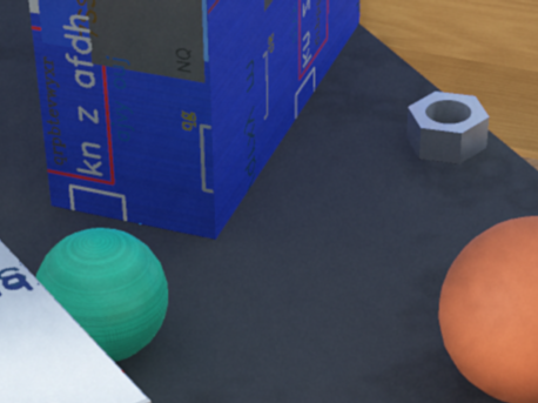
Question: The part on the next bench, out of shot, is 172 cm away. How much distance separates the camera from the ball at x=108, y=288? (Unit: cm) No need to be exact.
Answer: 52

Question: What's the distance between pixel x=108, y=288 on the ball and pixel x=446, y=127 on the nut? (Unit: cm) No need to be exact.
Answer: 17

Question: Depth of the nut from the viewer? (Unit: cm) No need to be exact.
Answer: 61

